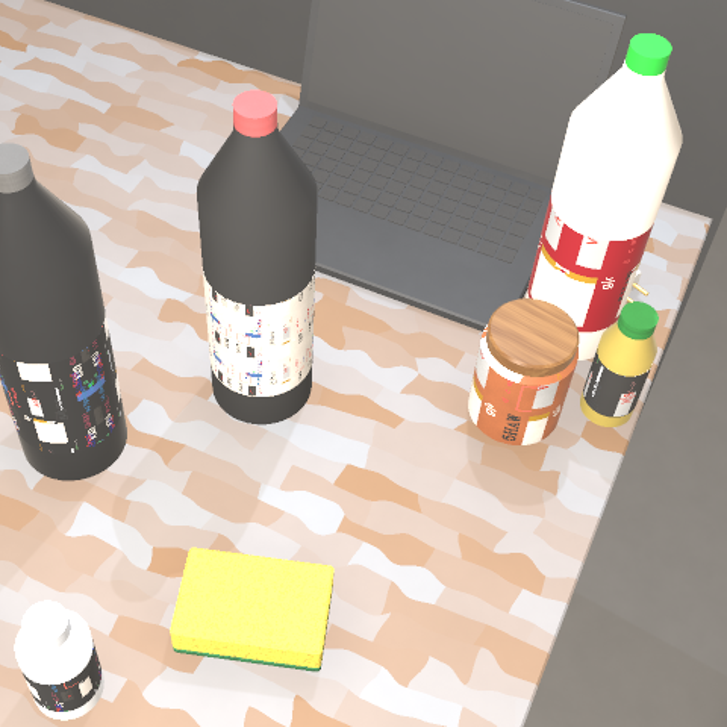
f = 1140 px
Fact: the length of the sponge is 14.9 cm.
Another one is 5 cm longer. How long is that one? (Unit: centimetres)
19.9 cm
